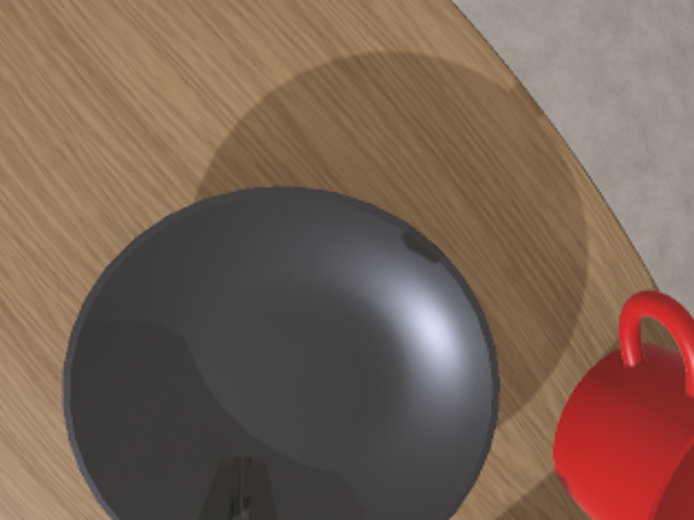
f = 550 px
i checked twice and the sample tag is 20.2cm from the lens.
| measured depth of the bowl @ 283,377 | 20.7cm |
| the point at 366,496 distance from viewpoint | 21cm |
